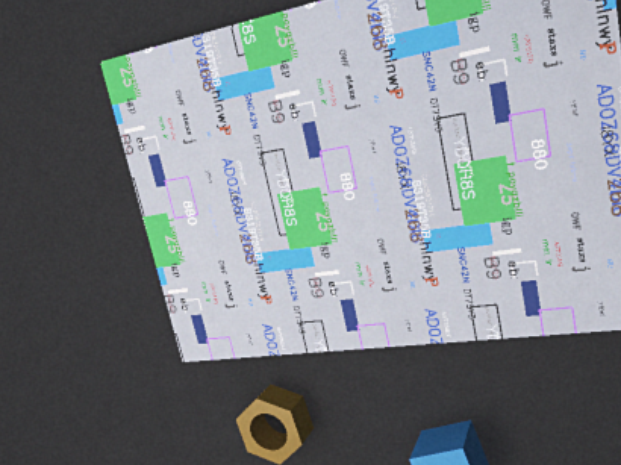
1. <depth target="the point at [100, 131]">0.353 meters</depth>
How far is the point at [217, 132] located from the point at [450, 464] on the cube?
0.184 meters.
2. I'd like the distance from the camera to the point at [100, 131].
0.353 meters.
